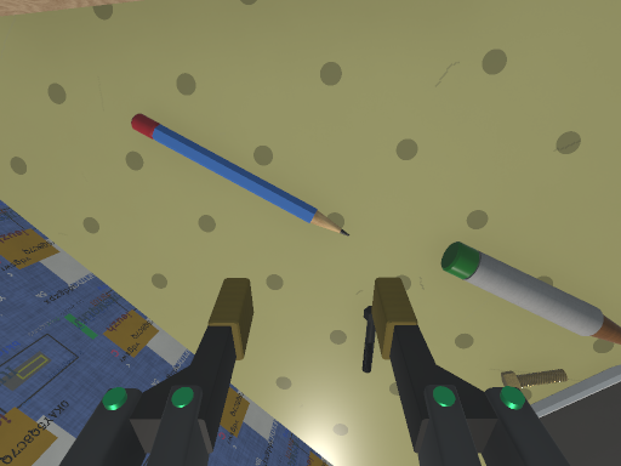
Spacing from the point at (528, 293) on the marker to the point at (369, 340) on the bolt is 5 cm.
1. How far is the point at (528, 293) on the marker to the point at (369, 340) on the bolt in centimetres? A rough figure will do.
5 cm
